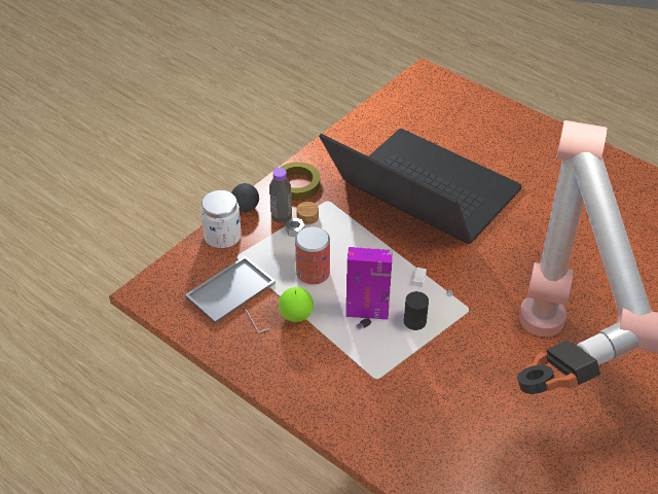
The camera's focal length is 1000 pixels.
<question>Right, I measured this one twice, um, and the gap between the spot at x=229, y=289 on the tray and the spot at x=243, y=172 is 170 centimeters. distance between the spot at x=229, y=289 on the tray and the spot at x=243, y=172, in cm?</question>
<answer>No need to estimate: it's 170 centimeters.</answer>
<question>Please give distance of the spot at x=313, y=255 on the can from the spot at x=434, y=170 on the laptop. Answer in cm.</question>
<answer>I get 54 centimeters.</answer>
